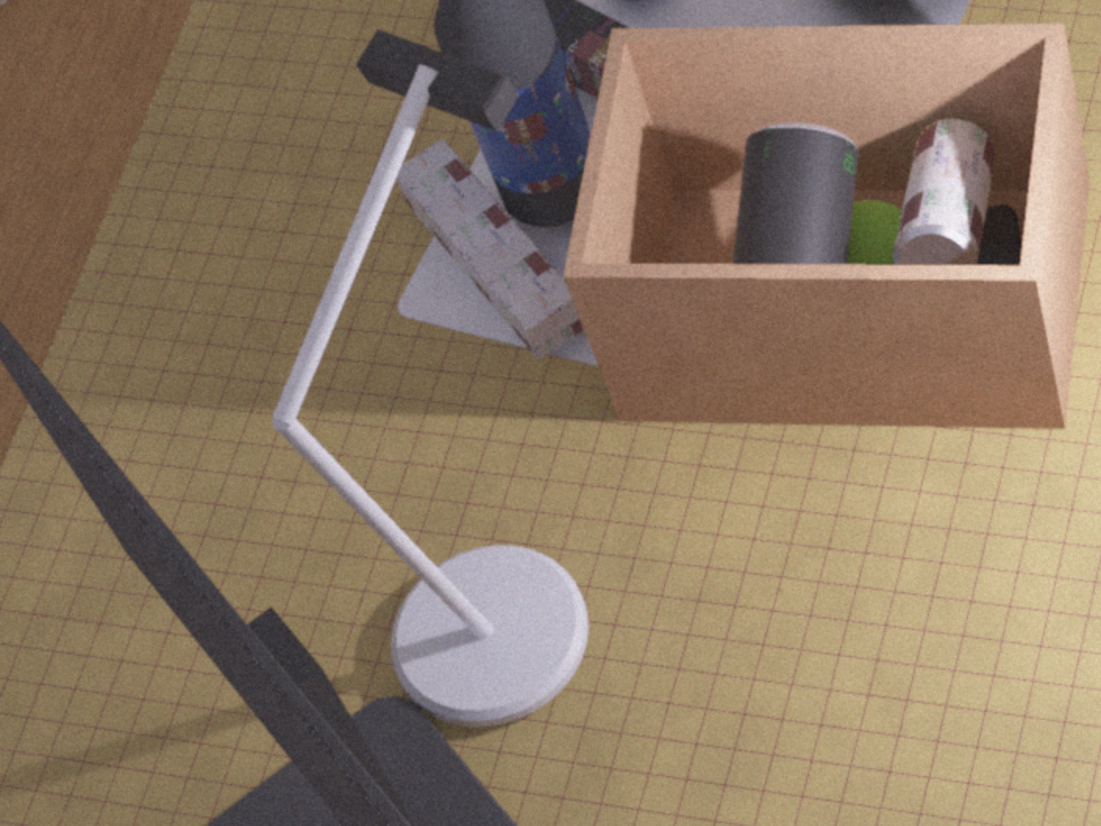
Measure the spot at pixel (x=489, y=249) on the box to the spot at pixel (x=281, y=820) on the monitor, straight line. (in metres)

0.43 m.

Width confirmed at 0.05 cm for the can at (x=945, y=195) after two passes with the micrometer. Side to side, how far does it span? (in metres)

Roughly 0.05 m. The 0.05 cm figure must have the wrong number or unit.

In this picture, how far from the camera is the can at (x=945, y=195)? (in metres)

2.17 m.

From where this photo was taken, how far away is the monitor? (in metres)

2.16 m.

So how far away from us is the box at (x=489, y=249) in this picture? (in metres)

2.34 m.

